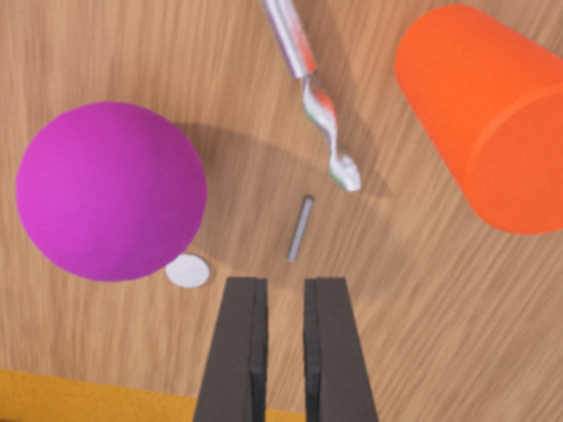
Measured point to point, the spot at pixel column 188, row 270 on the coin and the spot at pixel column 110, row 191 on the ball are 8 centimeters apart.
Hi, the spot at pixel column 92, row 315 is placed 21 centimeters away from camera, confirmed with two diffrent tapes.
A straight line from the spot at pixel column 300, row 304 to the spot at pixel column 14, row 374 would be 14 centimeters long.
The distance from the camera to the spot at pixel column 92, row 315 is 21 centimeters.
